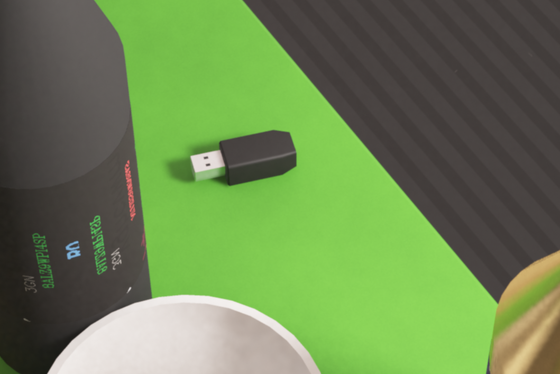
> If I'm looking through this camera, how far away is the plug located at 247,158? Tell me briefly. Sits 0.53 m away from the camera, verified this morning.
The answer is 0.53 m.
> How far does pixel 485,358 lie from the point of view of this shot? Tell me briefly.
0.5 m.
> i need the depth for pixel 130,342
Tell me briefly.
The camera is 0.482 m from pixel 130,342.
